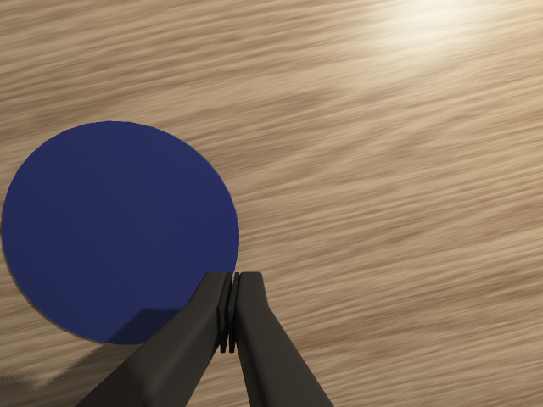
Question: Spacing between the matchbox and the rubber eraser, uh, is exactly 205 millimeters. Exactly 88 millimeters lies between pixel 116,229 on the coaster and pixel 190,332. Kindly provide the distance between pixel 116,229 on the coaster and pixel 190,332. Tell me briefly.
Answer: The vector from pixel 116,229 on the coaster to pixel 190,332 has a length of 88 millimeters.

